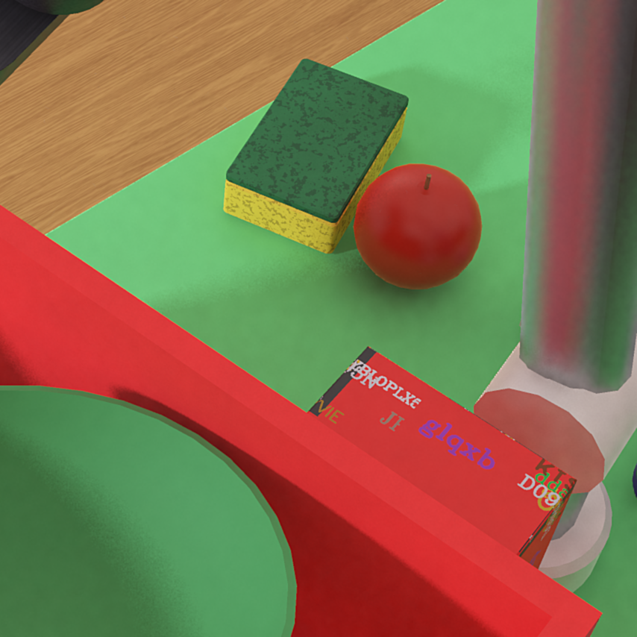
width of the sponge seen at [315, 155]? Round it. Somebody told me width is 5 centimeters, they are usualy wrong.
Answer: 7 centimeters
